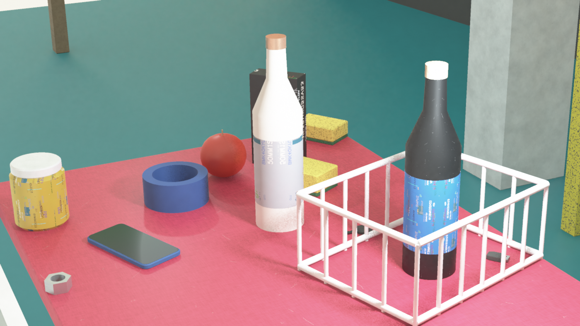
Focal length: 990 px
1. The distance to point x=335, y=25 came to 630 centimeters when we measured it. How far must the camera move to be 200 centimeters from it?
430 centimeters
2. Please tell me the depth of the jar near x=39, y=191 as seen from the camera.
approx. 181 centimeters
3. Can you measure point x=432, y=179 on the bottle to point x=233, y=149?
approx. 57 centimeters
